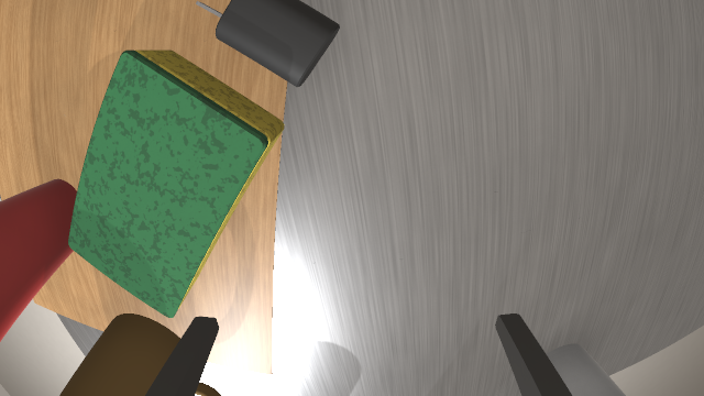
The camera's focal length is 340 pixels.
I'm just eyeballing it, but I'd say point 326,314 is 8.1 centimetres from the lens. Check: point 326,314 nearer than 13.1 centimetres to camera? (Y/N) N
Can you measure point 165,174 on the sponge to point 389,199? 10.5 centimetres
